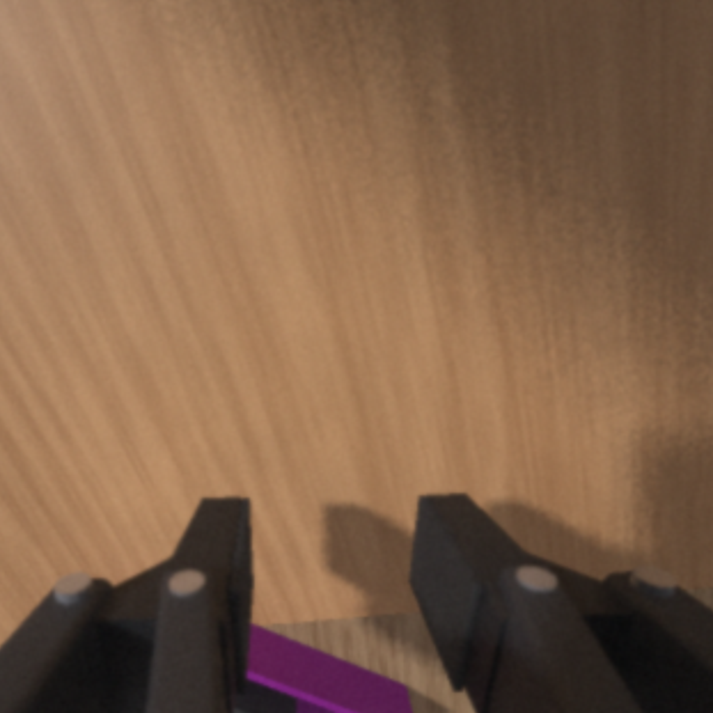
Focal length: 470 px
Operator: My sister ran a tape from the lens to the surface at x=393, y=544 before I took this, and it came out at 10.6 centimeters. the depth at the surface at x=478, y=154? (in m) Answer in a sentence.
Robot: The camera is 0.091 m from the surface at x=478, y=154.
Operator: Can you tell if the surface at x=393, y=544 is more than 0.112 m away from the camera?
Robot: no
